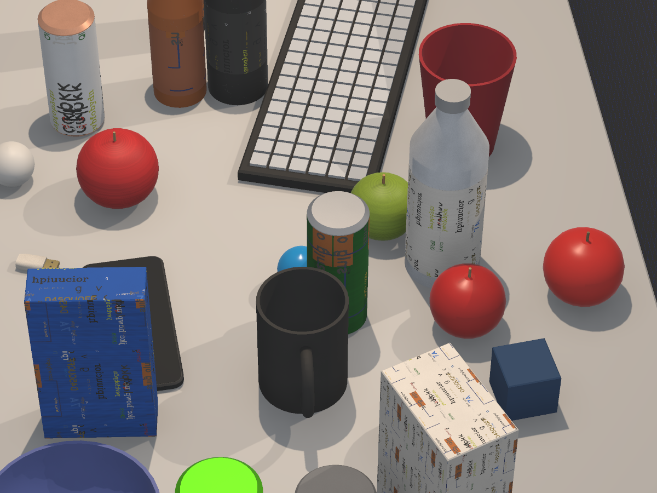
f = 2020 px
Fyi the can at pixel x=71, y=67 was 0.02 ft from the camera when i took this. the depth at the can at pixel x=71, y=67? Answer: 0.02 ft can't be right. It looks like about 6.2 ft.
